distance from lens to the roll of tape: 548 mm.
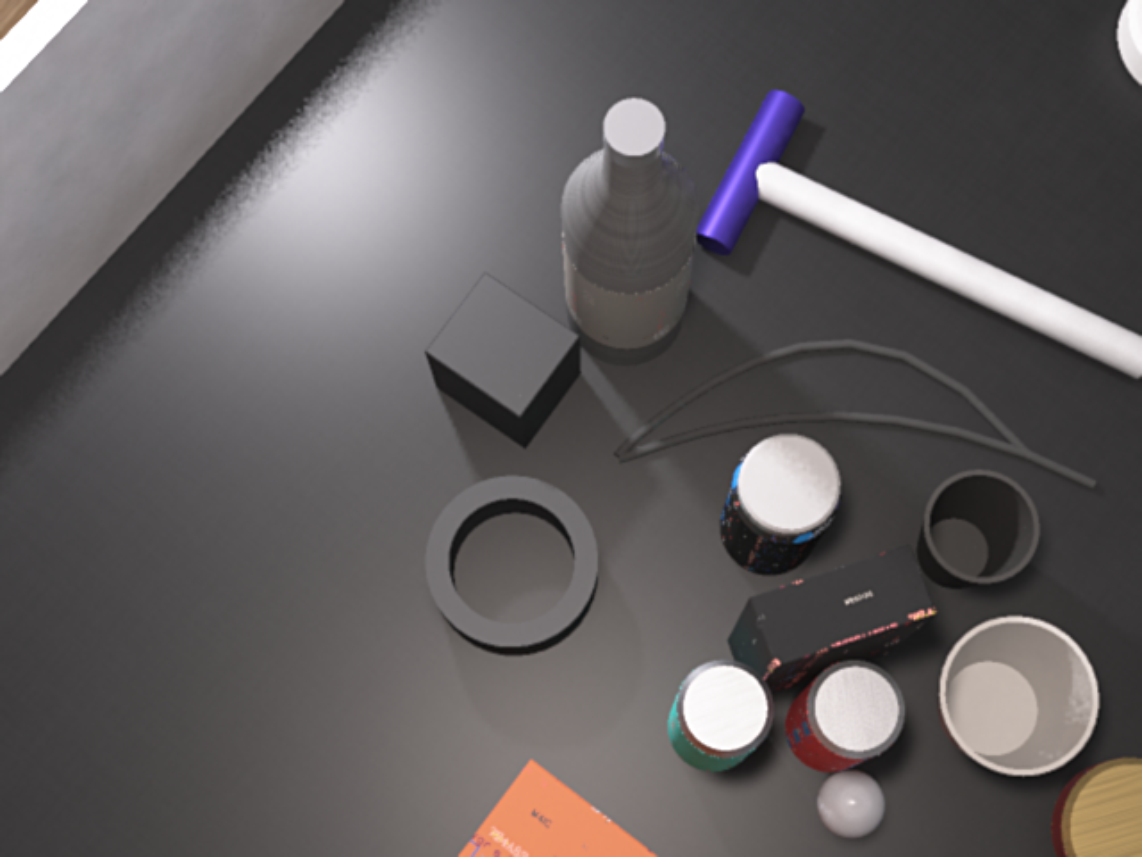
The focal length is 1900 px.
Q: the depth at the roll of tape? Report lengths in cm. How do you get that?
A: Depth ≈ 54.8 cm, as given
So the depth is 54.8 cm.
